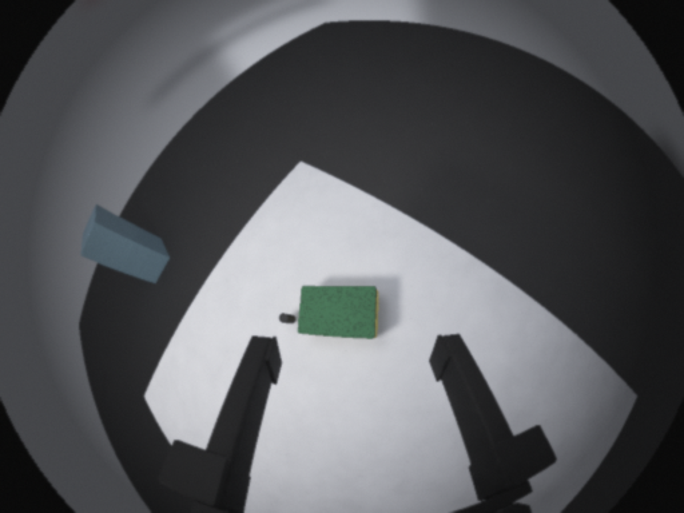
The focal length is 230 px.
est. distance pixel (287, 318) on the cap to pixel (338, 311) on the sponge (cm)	8
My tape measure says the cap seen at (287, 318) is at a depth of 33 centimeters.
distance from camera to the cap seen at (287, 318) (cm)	33
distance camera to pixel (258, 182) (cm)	180
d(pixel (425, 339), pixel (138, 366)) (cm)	287
